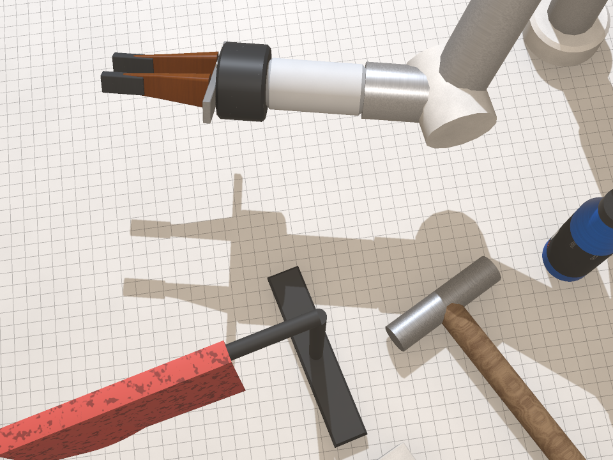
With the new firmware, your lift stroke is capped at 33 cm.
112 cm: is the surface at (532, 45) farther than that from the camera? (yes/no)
No.
